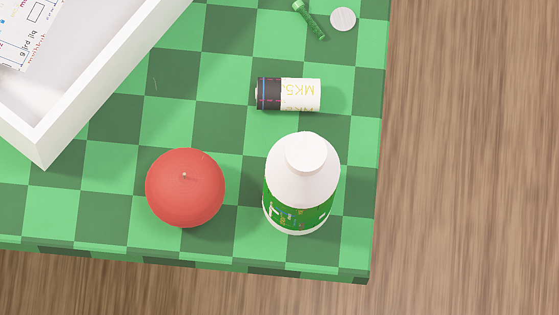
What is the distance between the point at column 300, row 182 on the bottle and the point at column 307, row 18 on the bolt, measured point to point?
roughly 0.2 meters

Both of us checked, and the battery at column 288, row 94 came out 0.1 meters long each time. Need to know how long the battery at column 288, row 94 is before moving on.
0.1 meters

